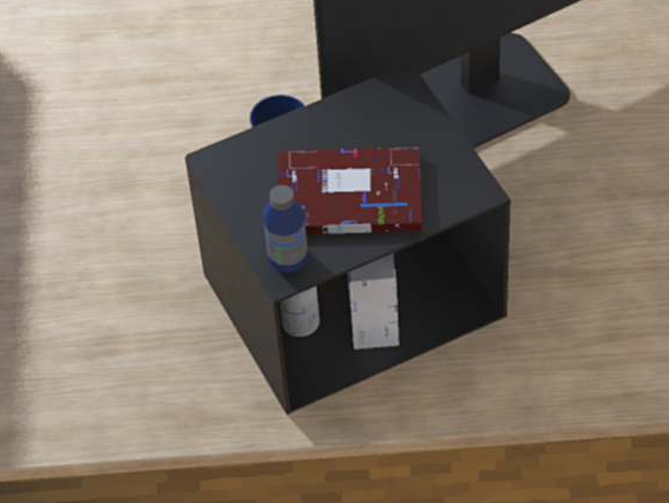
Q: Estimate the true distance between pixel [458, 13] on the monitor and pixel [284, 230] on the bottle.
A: 0.57 metres
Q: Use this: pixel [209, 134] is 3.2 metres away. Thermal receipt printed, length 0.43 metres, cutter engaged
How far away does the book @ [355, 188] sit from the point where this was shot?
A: 2.76 metres
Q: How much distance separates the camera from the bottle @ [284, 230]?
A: 2.64 metres
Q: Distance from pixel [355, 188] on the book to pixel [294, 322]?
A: 0.26 metres
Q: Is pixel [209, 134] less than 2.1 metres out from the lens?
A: no
